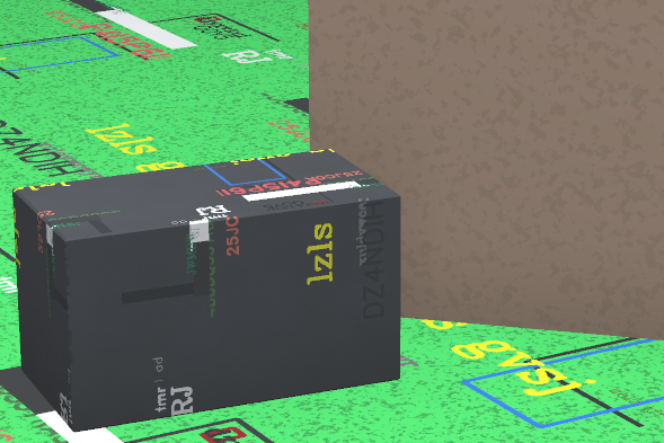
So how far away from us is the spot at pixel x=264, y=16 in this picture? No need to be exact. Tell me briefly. 147 cm or so.
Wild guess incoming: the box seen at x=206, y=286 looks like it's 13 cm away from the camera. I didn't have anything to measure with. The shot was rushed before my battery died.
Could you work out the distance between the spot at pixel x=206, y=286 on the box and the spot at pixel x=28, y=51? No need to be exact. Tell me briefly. It's about 54 cm.
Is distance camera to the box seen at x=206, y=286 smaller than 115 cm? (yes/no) yes
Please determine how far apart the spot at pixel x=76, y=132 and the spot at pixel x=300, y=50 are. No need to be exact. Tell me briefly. roughly 20 cm
